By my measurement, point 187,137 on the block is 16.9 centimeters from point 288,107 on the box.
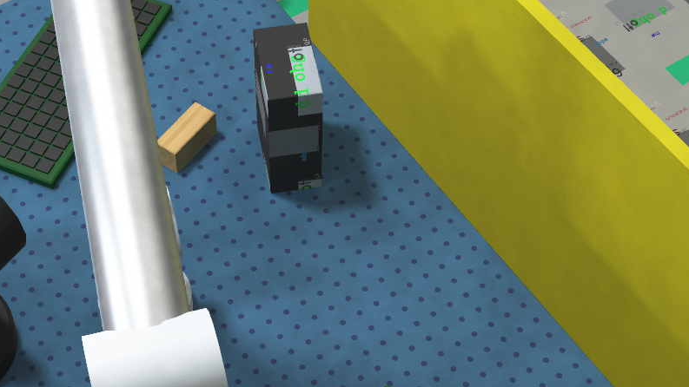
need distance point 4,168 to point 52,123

7.8 centimeters

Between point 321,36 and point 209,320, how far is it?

133 centimeters

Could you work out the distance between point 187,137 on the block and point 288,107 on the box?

16.9 centimeters

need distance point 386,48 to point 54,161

57.9 centimeters

